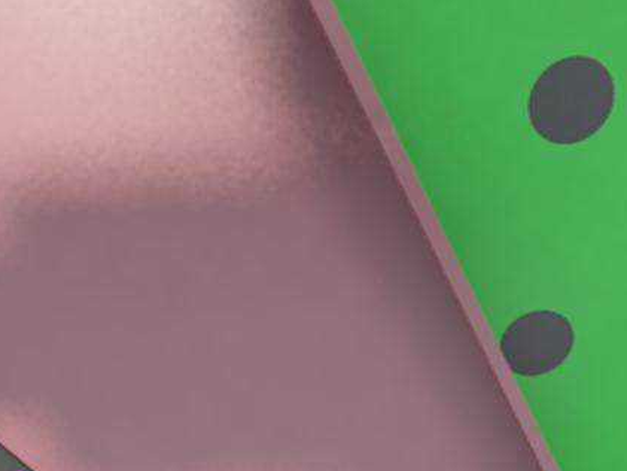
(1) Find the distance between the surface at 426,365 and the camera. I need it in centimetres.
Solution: 12.7 cm
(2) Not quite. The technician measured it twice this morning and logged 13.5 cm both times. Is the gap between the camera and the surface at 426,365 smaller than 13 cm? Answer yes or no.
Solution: no
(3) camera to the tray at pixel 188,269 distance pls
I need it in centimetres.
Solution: 12.4 cm
